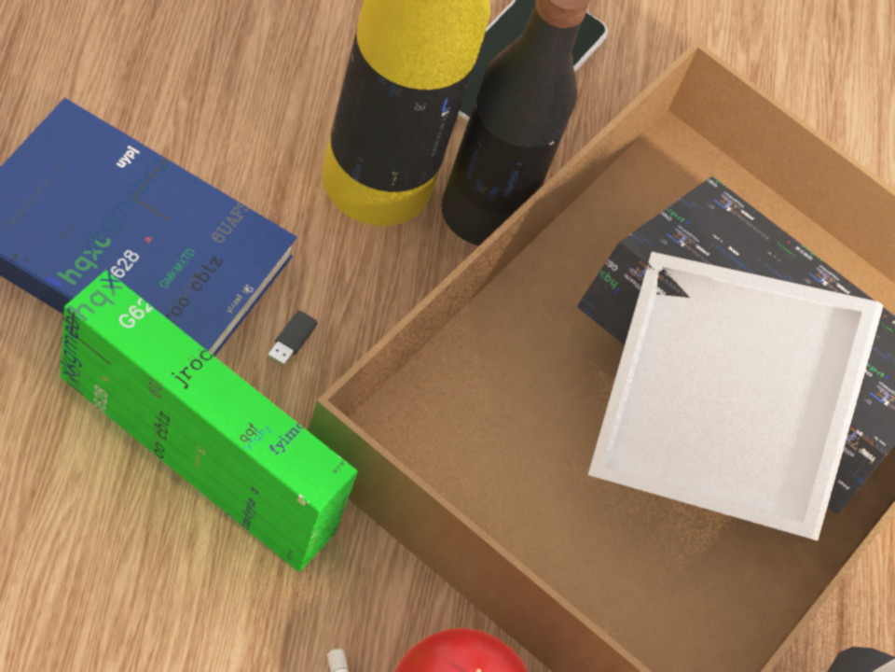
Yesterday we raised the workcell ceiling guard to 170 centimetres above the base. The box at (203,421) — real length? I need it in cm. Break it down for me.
Distance ≈ 117.9 cm
Edge pixels: (64, 306), (337, 529)
Size in the image = sqrt((337 - 64)^2 + (529 - 306)^2) = 353 px
Focal length ≈ 2010 px
True size = distance * size in the image / focal length = 117.9 * 353 / 2010 = 20.7 cm
